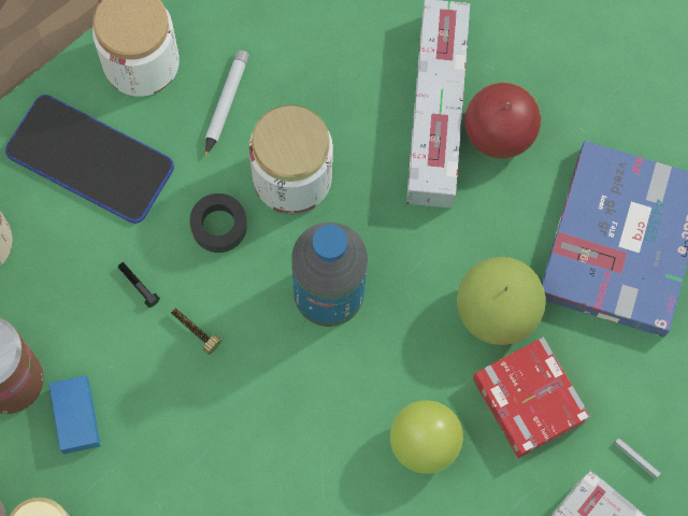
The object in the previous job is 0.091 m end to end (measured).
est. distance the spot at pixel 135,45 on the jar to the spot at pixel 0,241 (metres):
0.22
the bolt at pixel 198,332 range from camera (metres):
1.47
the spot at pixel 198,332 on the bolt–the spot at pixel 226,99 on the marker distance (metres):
0.24
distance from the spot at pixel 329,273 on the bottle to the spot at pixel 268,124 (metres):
0.17
